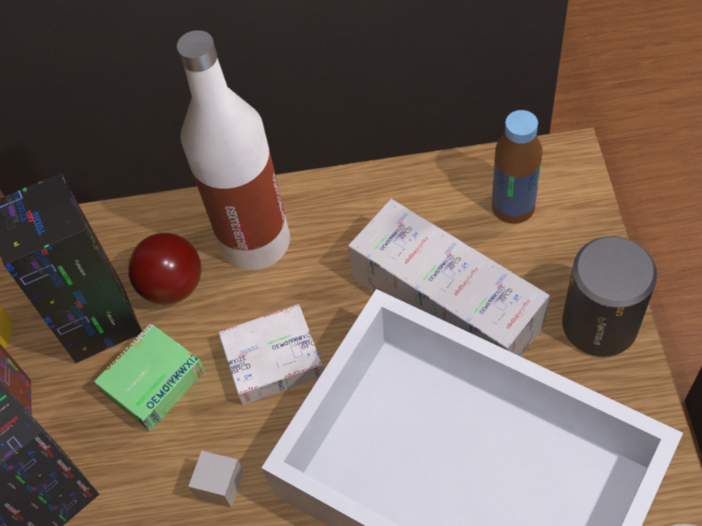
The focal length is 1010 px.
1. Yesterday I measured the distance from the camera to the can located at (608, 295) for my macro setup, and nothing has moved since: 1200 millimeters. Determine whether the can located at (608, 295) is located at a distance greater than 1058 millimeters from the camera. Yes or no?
yes
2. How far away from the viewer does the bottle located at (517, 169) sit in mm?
1324
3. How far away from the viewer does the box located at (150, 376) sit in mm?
1316
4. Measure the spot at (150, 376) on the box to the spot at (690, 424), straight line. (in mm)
1656
